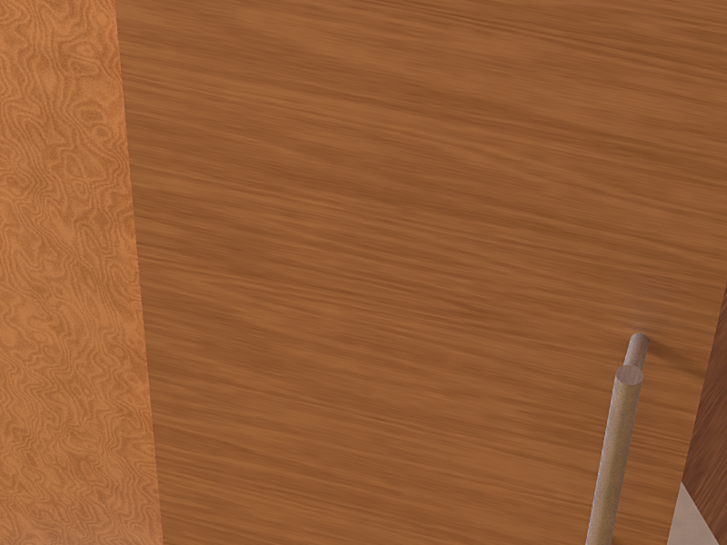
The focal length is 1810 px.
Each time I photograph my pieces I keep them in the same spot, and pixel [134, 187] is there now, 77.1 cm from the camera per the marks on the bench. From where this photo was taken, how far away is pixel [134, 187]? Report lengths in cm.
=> 77.1
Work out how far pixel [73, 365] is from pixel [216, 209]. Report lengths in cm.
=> 17.1
